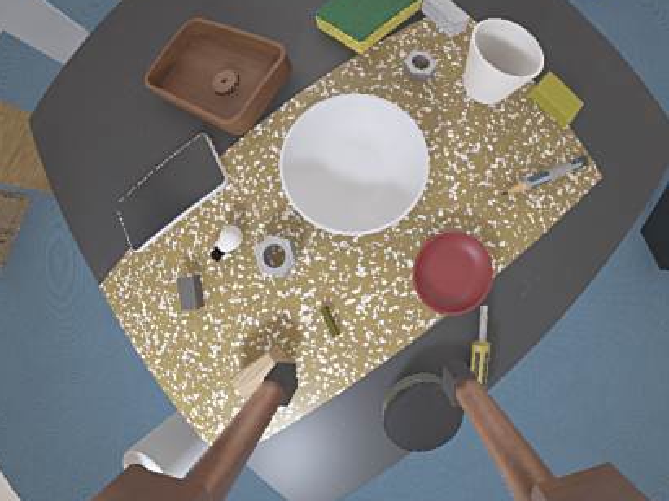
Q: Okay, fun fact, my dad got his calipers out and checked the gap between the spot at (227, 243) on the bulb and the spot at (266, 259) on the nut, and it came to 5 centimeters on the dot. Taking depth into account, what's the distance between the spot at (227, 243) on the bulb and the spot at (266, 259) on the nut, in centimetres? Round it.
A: 5 centimeters
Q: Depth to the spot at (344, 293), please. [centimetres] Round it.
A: about 37 centimeters
